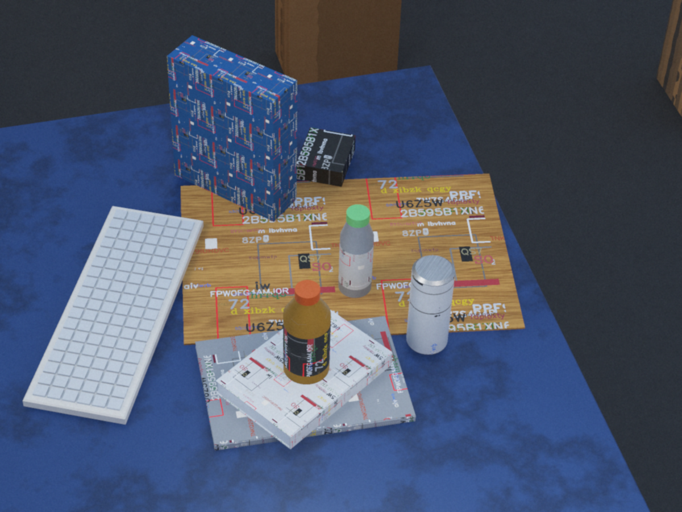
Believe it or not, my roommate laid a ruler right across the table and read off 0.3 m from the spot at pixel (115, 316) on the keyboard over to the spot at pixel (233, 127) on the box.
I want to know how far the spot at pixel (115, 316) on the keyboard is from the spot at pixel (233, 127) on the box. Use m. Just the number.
0.3
